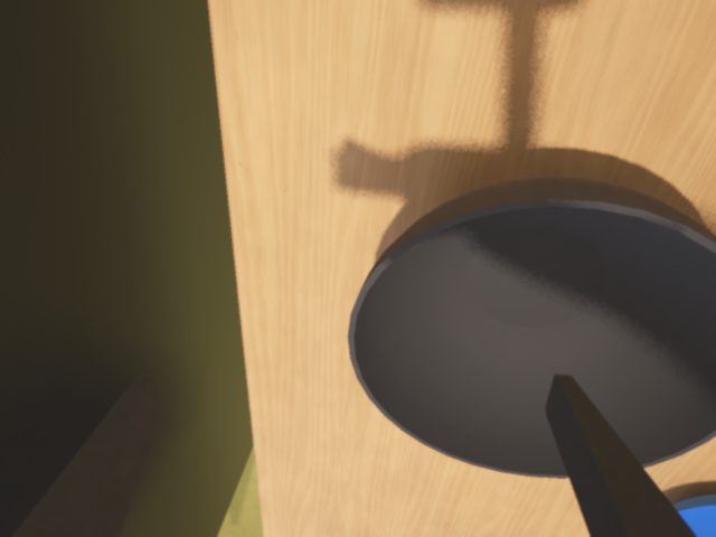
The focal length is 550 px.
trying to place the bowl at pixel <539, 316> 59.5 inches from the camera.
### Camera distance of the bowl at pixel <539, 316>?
11.9 inches

